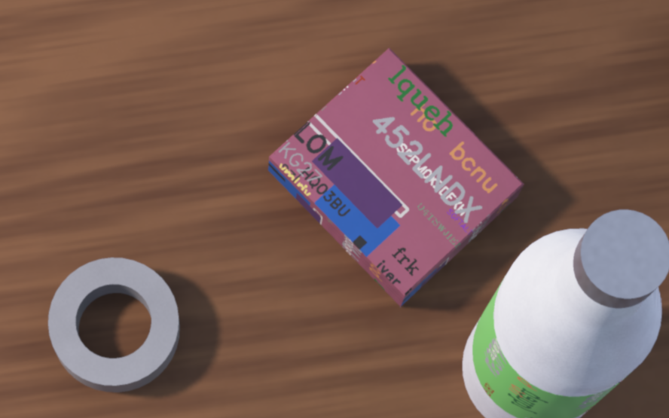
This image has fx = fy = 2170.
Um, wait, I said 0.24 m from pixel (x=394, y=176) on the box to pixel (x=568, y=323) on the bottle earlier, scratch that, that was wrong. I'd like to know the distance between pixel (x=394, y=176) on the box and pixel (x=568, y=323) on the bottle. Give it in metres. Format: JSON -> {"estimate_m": 0.182}
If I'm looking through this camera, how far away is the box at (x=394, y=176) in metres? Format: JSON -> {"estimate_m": 0.929}
